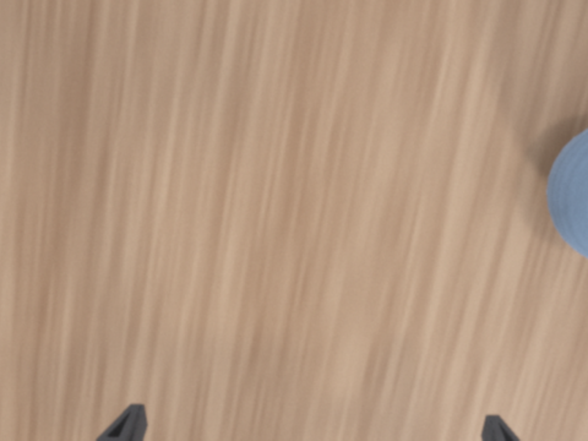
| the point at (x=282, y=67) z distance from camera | 19.5 centimeters |
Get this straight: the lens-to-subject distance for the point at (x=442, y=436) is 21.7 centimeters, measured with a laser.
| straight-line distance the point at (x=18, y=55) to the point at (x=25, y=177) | 3.9 centimeters |
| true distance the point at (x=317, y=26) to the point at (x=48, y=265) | 12.1 centimeters |
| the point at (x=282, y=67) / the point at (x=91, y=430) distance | 14.6 centimeters |
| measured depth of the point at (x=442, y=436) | 21.7 centimeters |
